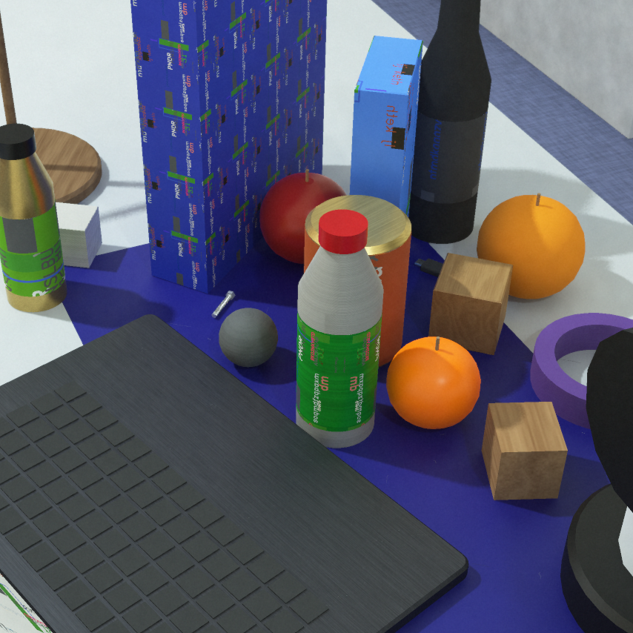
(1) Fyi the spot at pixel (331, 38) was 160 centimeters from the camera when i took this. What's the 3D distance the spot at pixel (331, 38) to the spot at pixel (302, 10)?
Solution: 46.5 centimeters
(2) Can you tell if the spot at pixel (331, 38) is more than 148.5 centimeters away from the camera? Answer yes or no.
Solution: yes
